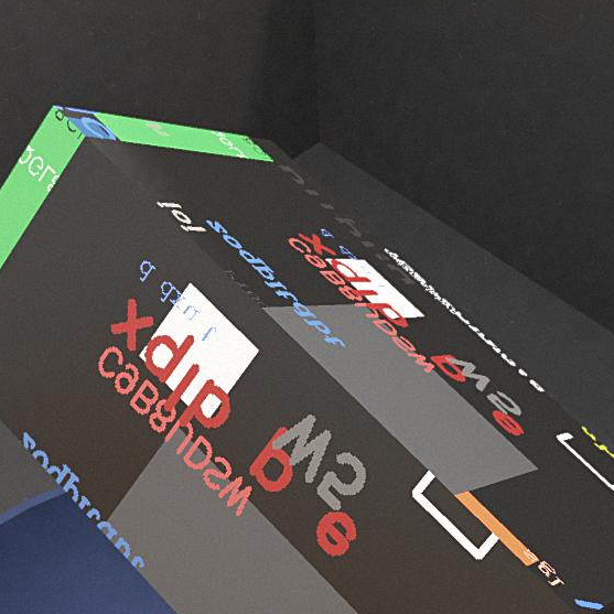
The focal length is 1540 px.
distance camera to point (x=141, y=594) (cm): 46
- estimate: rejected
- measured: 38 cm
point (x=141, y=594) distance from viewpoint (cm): 38
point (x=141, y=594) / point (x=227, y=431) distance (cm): 13
